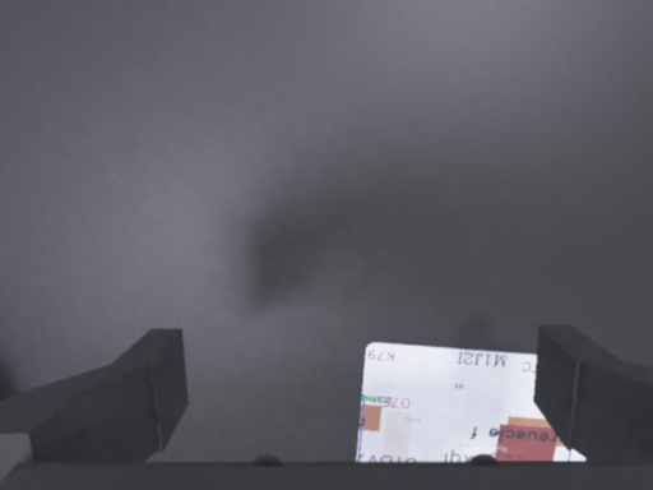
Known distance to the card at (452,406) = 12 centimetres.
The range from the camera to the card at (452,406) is 12 centimetres.
